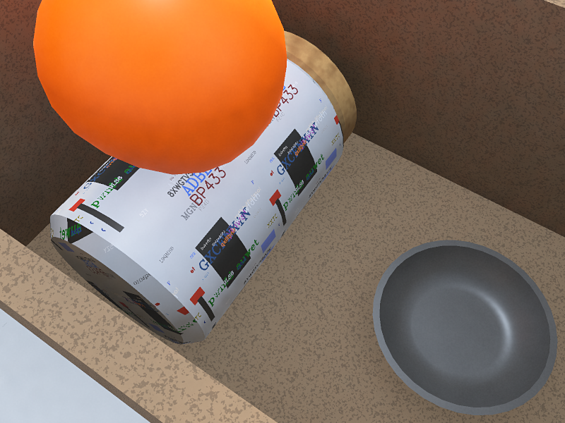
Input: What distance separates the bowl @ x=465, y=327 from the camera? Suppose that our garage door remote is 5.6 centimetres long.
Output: 24.7 centimetres
